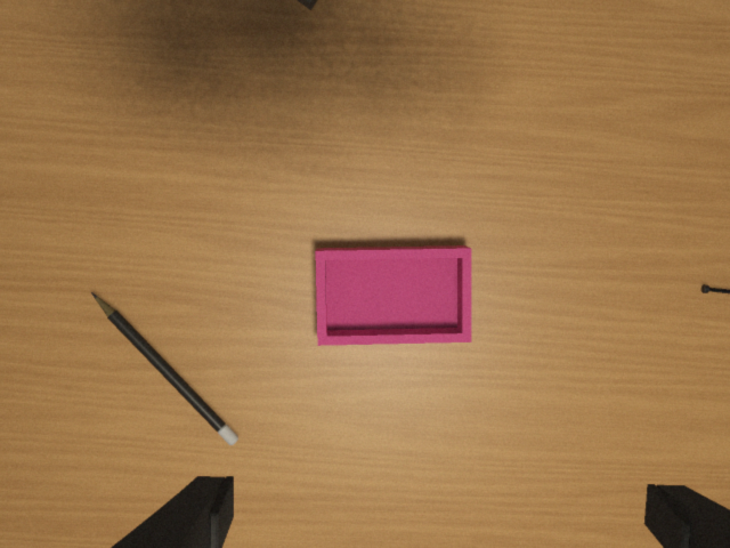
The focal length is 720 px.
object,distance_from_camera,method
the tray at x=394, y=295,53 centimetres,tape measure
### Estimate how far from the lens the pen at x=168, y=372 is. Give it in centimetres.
52.5 cm.

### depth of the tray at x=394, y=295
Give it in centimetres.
53 cm.

